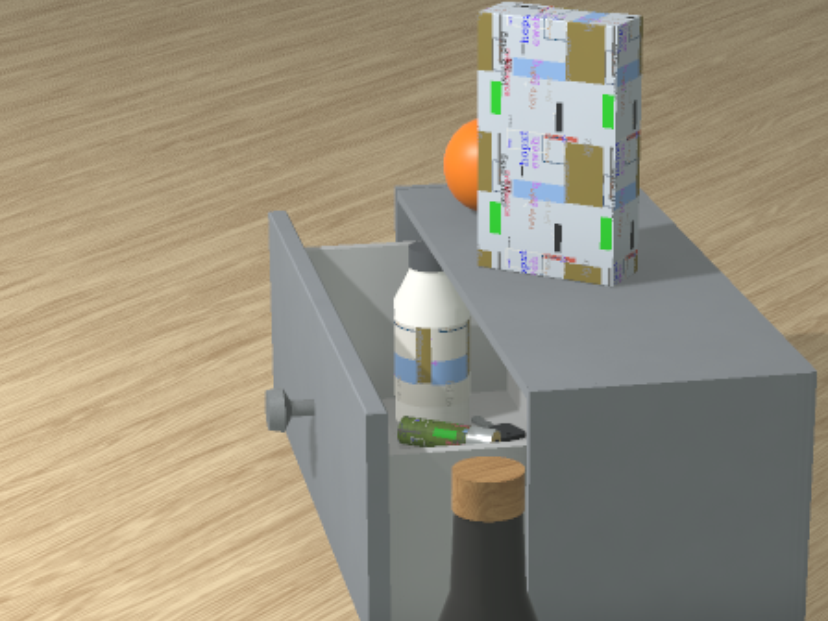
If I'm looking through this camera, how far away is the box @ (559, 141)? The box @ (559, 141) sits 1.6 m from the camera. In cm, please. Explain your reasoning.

Depth = 160.0 cm (given)
Answer: 160.0 cm
